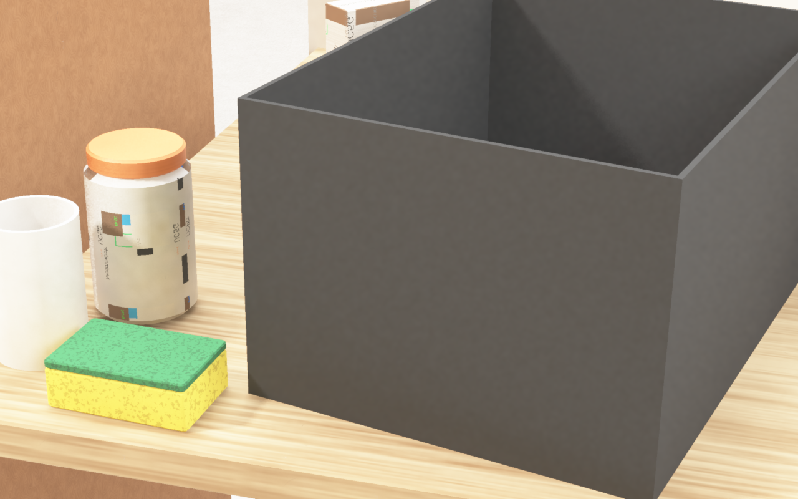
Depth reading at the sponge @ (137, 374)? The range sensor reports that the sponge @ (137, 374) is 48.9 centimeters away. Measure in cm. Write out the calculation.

Depth = 48.9 cm (as stated)
So the depth is 48.9 cm.
